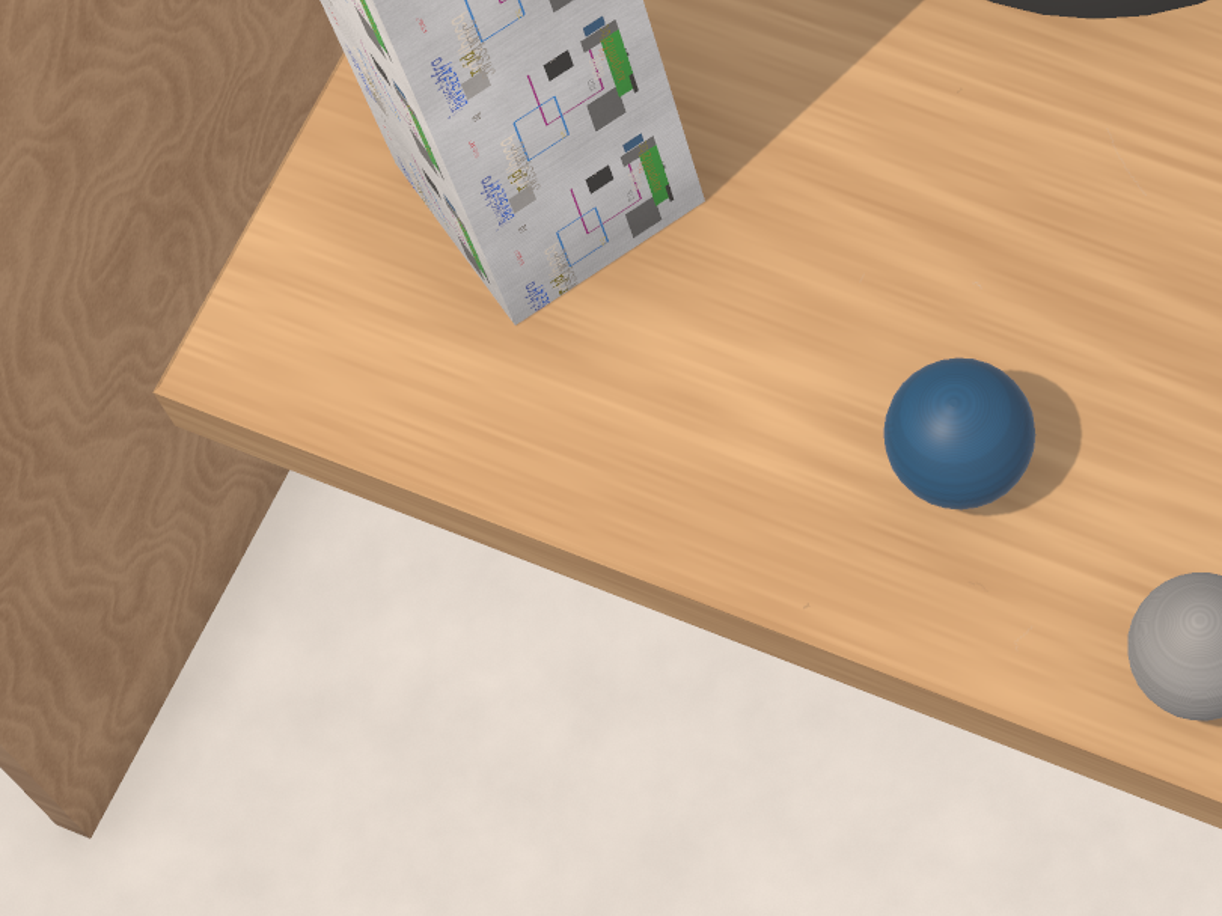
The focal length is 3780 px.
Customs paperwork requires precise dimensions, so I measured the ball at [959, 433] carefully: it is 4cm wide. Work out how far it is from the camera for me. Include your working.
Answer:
True span ≈ 4.0 cm (from the question)
Opposite edges: (885, 433), (1034, 433)
Span in pixels = 1034 - 885 = 149 px
Distance = focal length * true span / span in pixels = 3780 * 4.0 / 149 = 101.5 cm
